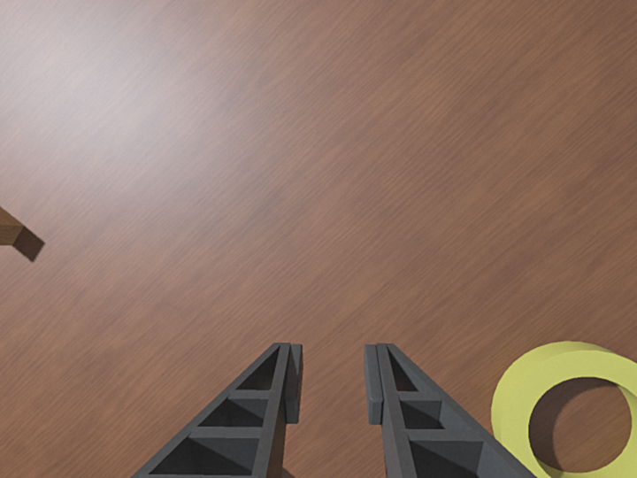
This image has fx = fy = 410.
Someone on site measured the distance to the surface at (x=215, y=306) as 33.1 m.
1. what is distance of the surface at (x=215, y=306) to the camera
Roughly 33.1 cm. The 33.1 m figure must have the wrong number or unit.
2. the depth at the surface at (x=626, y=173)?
28.7 cm
